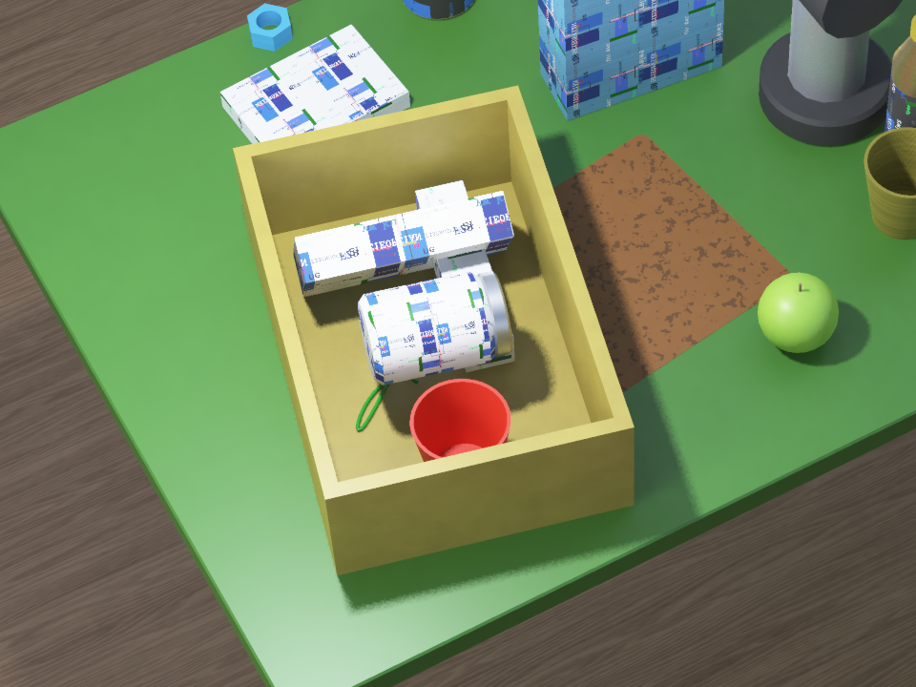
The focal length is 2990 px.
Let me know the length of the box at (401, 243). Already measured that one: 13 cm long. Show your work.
Actual size: about 13.0 cm (as stated)
No estimate is needed, so the answer is 13.0 cm.
